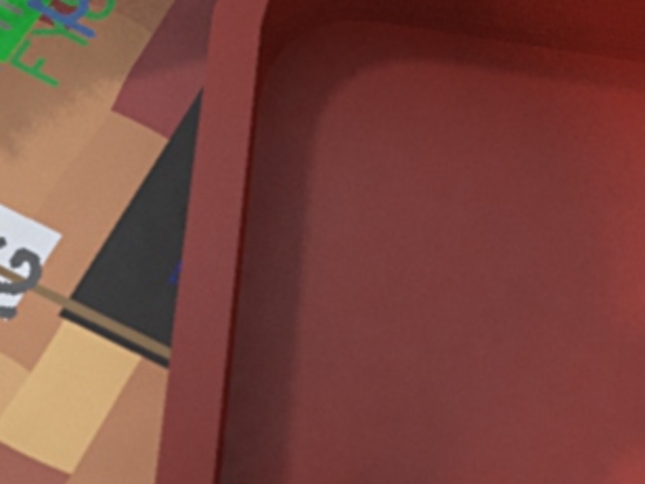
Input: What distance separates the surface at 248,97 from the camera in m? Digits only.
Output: 0.109
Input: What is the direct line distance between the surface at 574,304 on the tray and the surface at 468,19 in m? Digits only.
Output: 0.061
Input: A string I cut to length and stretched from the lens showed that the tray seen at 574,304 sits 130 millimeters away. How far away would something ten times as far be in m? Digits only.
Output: 1.3
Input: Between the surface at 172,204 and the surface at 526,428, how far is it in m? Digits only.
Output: 0.077
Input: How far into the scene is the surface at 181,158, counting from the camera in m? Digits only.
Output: 0.134
